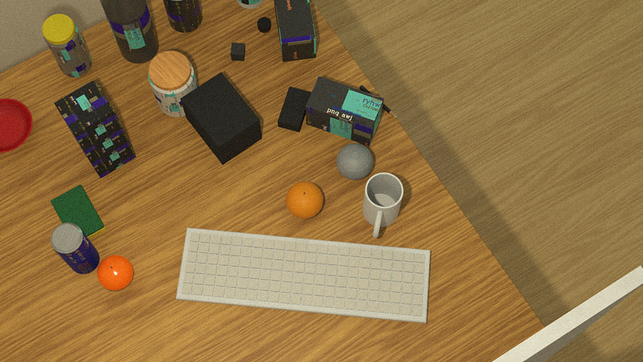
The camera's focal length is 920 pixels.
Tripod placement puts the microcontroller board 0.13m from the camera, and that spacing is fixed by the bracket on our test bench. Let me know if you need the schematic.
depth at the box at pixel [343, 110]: 1.65m.
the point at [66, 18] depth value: 1.65m.
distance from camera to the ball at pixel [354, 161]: 1.63m.
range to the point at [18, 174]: 1.69m.
